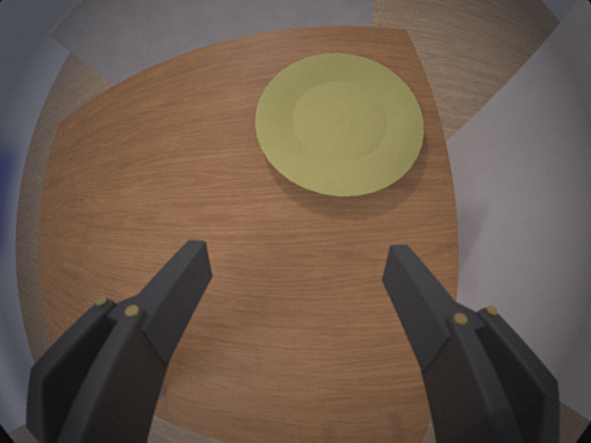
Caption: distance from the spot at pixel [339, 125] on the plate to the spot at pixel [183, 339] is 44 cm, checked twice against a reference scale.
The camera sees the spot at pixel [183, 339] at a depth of 32 cm.
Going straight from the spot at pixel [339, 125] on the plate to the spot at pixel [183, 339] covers 44 cm.
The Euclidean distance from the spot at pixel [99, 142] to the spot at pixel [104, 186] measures 15 cm.
